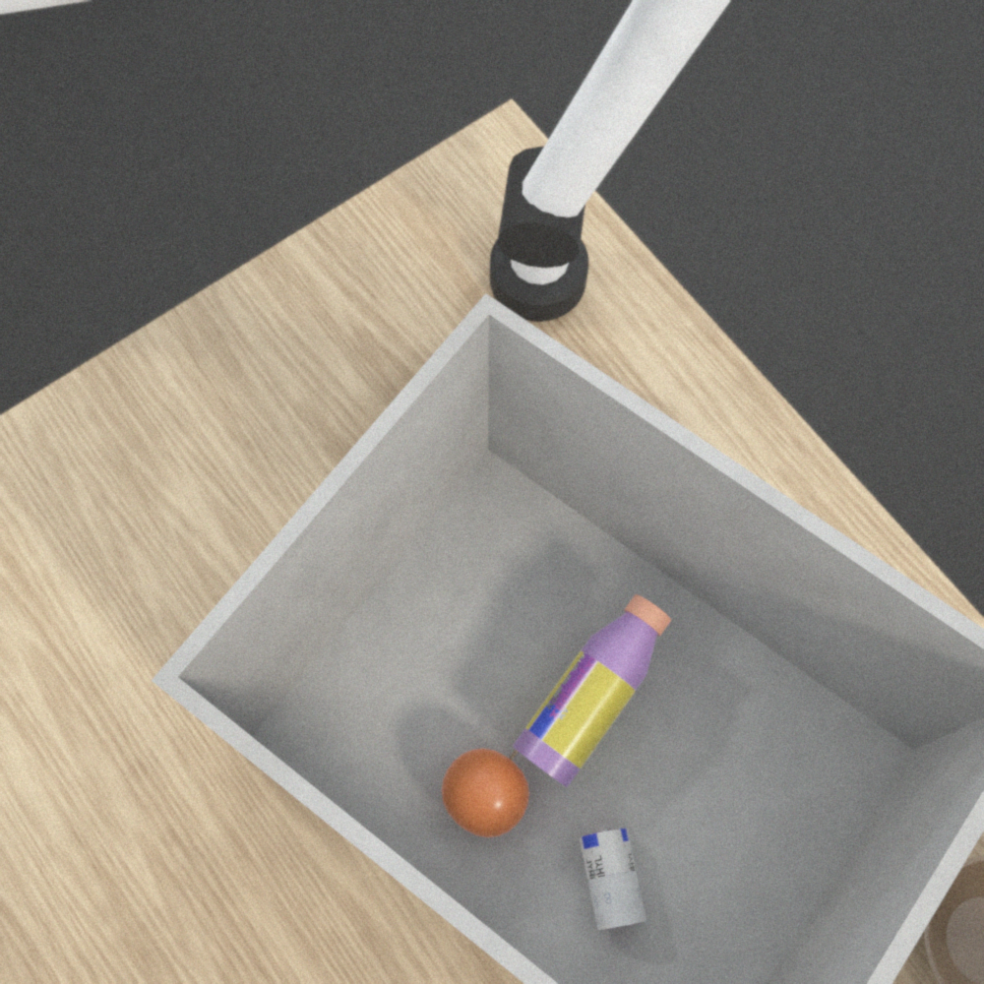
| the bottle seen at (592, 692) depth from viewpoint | 0.808m |
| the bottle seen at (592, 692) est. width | 0.045m |
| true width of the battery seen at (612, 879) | 0.032m |
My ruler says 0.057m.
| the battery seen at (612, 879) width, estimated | 0.057m |
